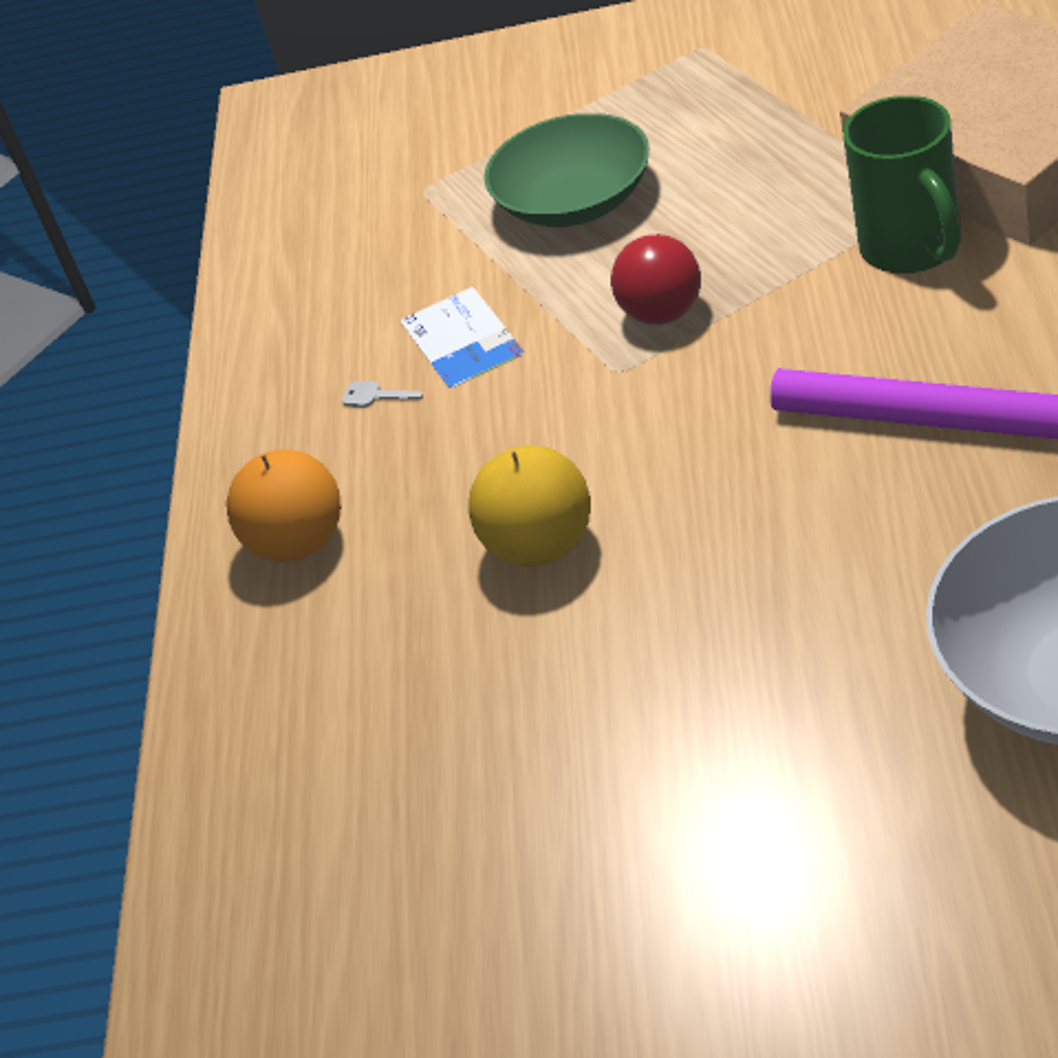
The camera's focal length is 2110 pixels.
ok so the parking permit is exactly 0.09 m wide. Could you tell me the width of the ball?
approx. 0.05 m
